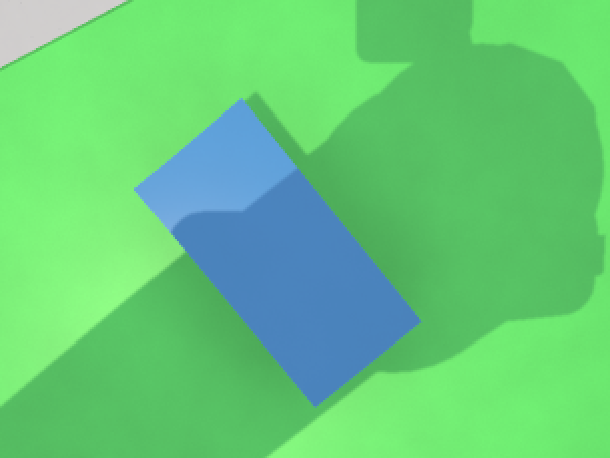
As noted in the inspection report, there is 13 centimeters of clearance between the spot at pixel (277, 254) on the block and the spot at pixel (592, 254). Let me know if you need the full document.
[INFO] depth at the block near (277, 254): 25 centimeters
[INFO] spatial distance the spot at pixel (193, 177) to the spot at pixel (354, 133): 7 centimeters
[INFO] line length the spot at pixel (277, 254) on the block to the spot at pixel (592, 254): 13 centimeters
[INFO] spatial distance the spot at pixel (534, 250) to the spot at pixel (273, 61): 13 centimeters
